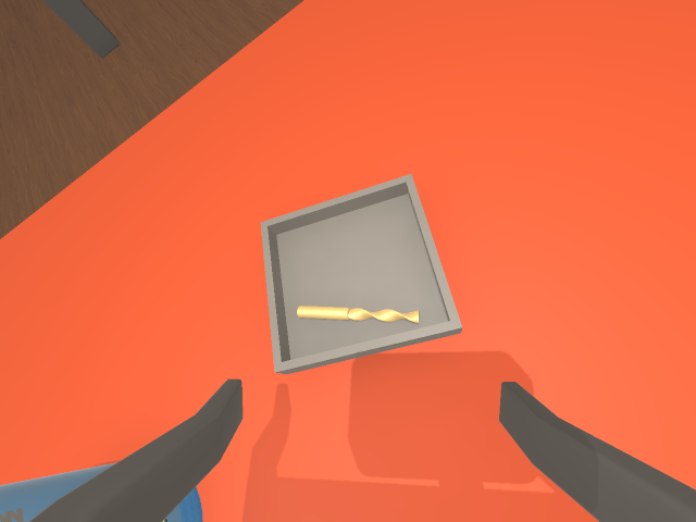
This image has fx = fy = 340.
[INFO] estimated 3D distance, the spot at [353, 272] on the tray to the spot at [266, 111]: 0.158 m
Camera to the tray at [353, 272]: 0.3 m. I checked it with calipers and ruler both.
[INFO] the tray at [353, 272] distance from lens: 0.3 m
